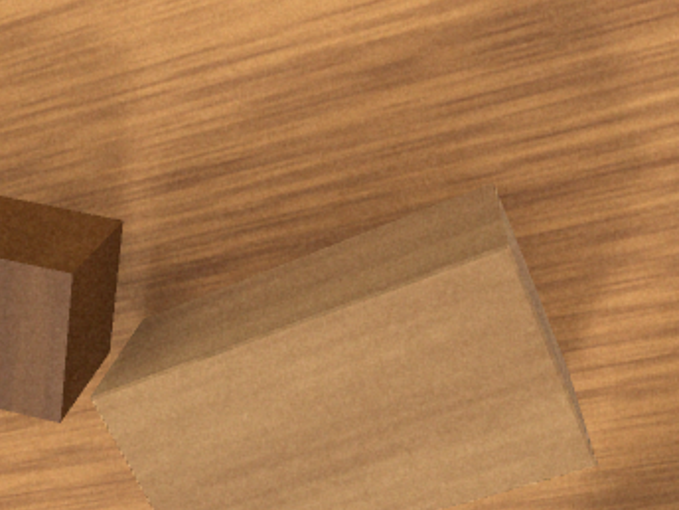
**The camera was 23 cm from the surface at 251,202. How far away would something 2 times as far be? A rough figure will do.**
That would be 46 cm.

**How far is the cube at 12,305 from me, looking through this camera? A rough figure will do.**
The range from the camera to the cube at 12,305 is 20 cm.

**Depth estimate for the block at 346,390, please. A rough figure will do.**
The block at 346,390 has a depth from the camera of 20 cm.

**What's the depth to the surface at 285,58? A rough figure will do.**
Along the camera's viewing axis, the surface at 285,58 is 22 cm out.

